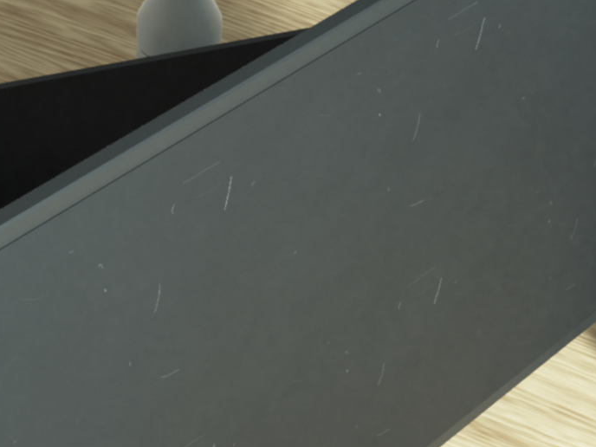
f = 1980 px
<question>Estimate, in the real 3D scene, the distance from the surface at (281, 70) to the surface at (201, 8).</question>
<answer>approx. 54.9 cm</answer>
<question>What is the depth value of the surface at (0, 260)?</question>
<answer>approx. 66.1 cm</answer>
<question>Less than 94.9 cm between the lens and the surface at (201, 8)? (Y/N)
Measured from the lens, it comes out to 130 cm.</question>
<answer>N</answer>
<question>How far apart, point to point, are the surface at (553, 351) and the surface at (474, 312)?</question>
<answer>approx. 12.8 cm</answer>
